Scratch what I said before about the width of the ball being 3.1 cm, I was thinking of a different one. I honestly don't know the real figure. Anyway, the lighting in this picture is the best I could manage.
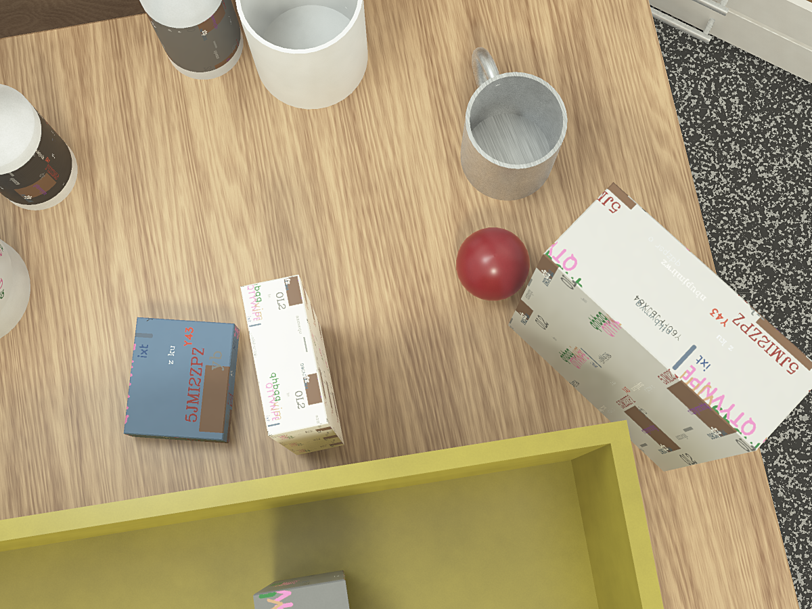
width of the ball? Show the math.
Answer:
Distance ~ 82.9 cm
Edge pixels: (456, 264), (529, 264)
Size in the image = 529 - 456 = 73 px
Focal length ~ 1130 px
Physical size = distance * size in the image / focal length = 82.9 * 73 / 1130 = 5.4 cm
